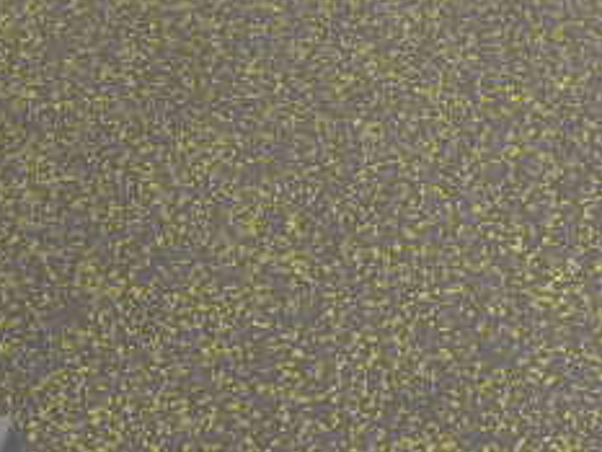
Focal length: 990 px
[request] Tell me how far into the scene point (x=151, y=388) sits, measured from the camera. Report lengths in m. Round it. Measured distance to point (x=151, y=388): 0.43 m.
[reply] 0.43 m
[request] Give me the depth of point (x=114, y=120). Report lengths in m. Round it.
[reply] 0.51 m
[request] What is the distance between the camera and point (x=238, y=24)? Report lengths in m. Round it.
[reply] 0.53 m
